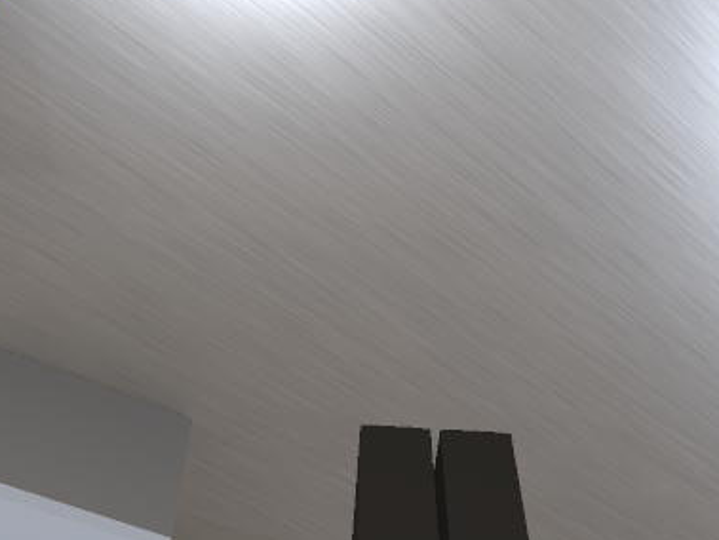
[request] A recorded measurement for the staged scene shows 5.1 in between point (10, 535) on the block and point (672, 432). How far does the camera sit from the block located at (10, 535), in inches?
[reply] 5.7
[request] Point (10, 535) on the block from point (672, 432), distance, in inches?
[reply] 5.1
